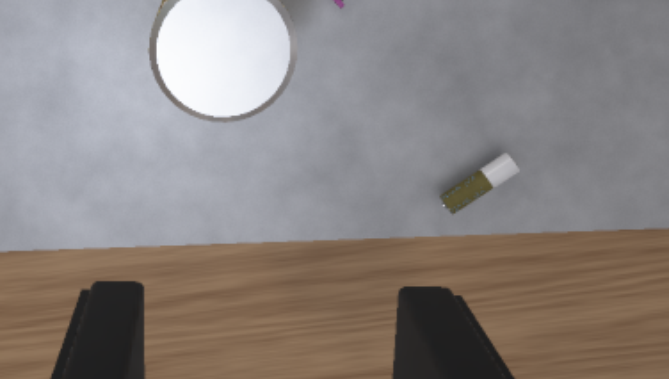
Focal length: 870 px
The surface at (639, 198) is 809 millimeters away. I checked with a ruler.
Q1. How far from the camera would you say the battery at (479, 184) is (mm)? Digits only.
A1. 763

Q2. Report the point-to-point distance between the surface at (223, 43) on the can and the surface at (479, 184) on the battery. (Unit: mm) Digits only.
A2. 292

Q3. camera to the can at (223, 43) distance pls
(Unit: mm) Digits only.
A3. 562

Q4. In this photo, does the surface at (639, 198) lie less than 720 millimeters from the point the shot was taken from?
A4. no

